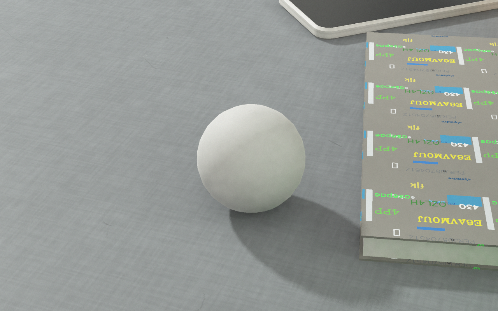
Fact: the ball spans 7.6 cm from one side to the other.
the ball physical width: 7.6 cm
